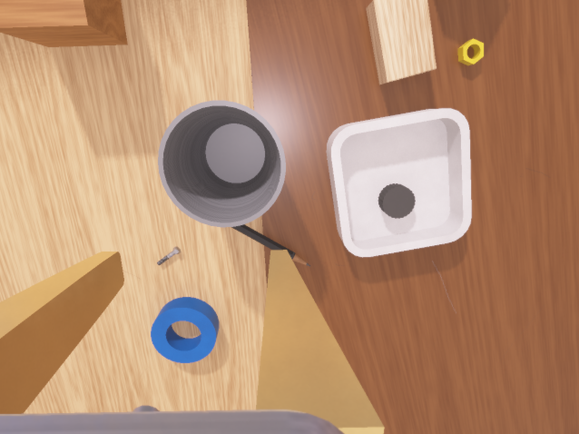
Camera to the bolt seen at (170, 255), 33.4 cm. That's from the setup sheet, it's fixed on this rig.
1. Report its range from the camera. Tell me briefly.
The depth is 33.4 cm.
